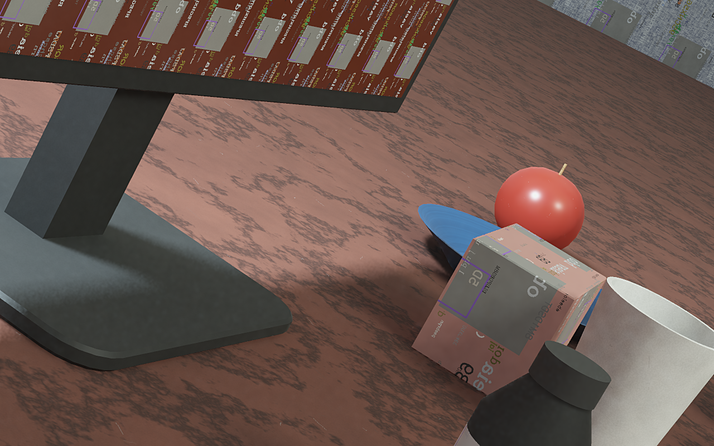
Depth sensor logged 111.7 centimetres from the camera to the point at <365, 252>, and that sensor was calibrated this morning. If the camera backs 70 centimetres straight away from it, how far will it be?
181.7 centimetres

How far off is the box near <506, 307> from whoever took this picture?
94.5 centimetres

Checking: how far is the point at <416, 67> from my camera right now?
106 centimetres

